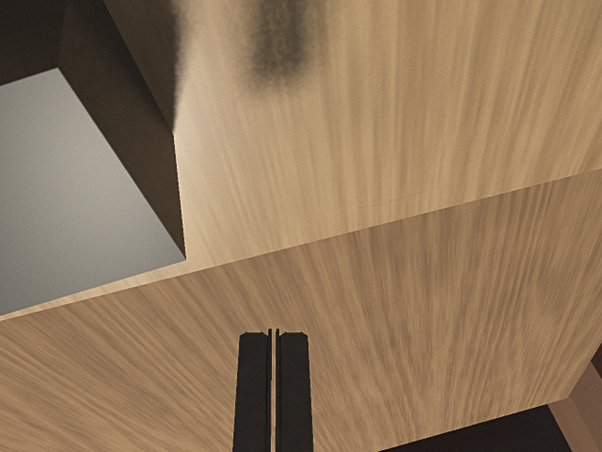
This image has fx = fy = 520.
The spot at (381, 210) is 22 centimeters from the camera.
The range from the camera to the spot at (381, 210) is 22 centimeters.
